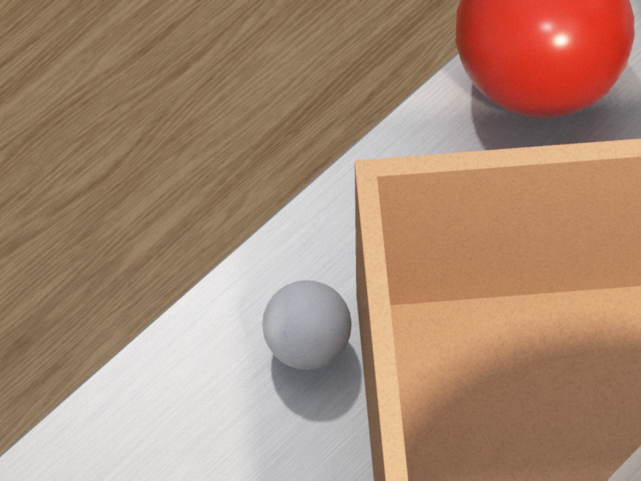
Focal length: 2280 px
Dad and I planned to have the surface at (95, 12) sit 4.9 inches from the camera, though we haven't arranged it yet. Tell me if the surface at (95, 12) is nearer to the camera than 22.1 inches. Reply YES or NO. NO.
